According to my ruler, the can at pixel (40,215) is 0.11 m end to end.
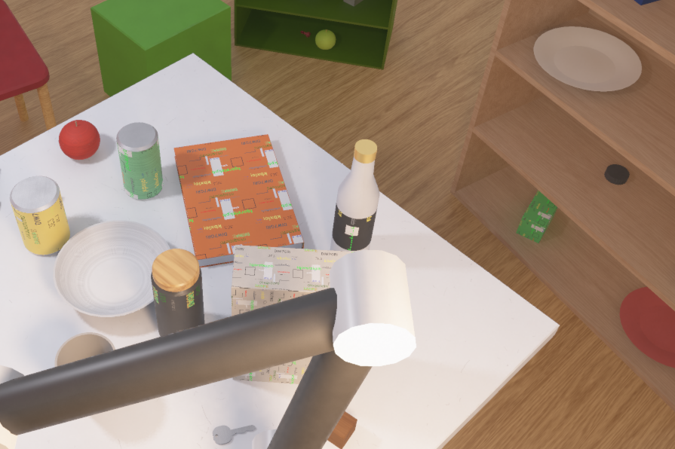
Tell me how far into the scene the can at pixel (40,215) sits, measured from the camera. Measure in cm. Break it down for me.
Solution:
Physical span ≈ 11.0 cm (your figure)
Endpoints: (29, 177), (53, 252)
Apparent span = √((53 − 29)² + (252 − 177)²) = 79 px
Focal length ≈ 790 px
Distance = focal length × physical span ÷ apparent span = 790 × 11.0 ÷ 79 = 110.0 cm
